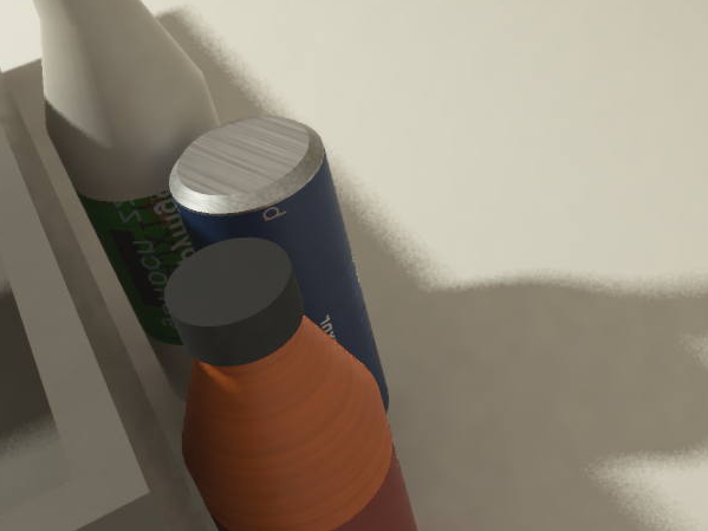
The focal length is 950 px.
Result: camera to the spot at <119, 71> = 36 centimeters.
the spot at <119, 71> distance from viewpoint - 36 centimeters.
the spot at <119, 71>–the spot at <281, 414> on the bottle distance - 17.1 centimeters.
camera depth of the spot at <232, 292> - 24.2 centimeters.
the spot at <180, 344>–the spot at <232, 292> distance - 20.7 centimeters.
